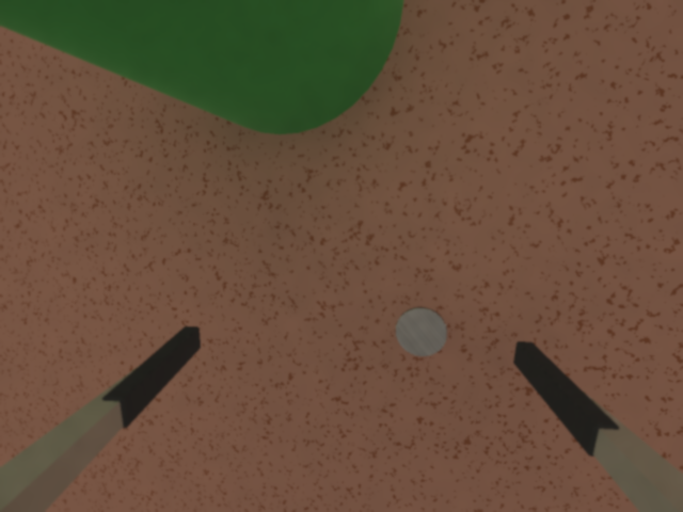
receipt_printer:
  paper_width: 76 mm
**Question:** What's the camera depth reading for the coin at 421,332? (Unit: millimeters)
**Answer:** 134 mm

